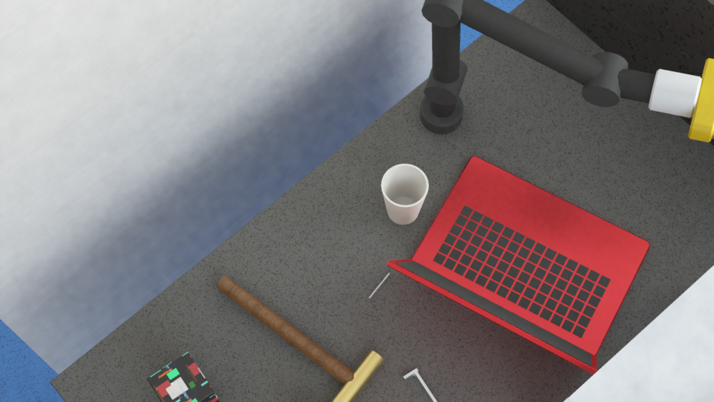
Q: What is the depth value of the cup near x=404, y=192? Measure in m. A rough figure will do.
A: 1.8 m
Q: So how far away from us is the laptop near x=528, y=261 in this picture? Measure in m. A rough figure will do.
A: 1.7 m
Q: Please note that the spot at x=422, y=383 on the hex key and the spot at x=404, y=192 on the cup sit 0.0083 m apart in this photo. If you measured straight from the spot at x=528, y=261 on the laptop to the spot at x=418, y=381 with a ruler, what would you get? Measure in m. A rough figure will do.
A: 0.3 m
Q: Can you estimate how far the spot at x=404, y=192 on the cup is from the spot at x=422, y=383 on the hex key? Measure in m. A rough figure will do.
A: It looks closer to 0.3 m, so I'd double-check that 0.0083 m.
